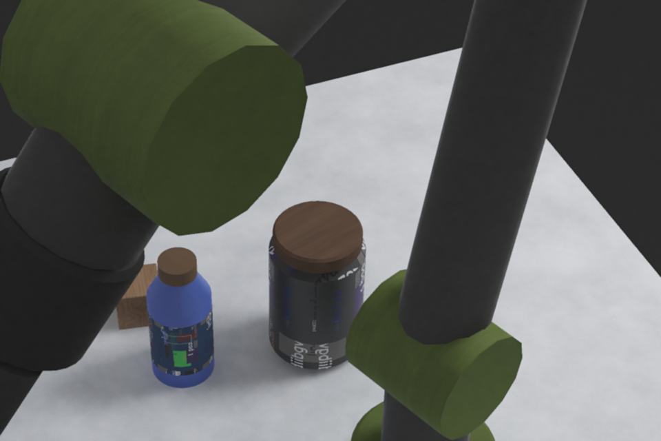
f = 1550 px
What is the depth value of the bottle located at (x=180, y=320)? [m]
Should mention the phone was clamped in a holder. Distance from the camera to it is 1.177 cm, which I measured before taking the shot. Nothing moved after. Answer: Roughly 1.177 meters. The 1.177 cm figure must have the wrong number or unit.
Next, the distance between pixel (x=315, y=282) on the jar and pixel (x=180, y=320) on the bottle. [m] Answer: 0.106 meters.
